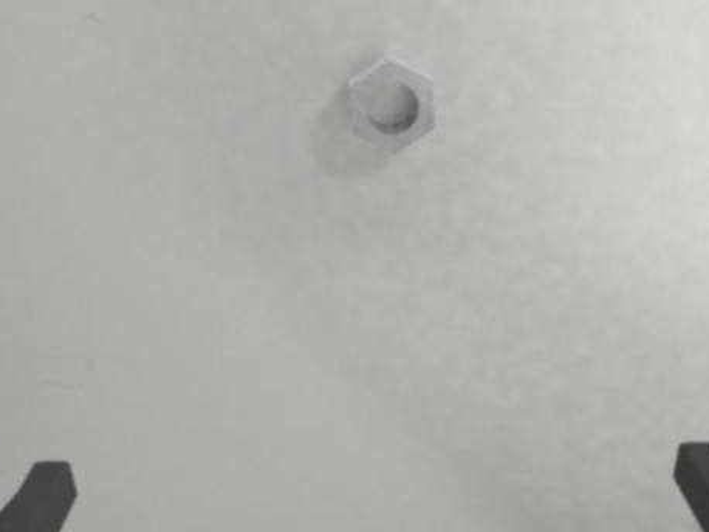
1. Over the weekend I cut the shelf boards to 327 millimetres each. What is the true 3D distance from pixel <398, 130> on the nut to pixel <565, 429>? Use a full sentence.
The straight-line distance between pixel <398, 130> on the nut and pixel <565, 429> is 108 millimetres.
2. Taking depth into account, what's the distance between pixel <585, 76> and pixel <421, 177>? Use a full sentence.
A straight line from pixel <585, 76> to pixel <421, 177> would be 47 millimetres long.
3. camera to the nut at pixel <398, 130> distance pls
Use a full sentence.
The scene depth at the nut at pixel <398, 130> is 177 millimetres.
